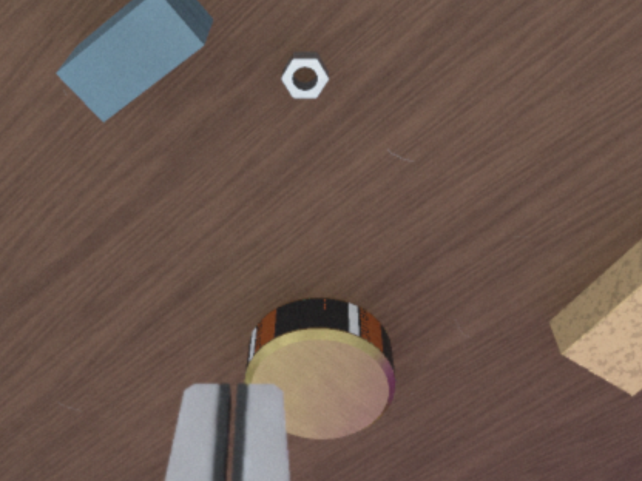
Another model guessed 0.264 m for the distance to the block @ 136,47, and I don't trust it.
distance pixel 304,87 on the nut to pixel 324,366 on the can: 0.155 m
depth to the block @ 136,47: 0.329 m
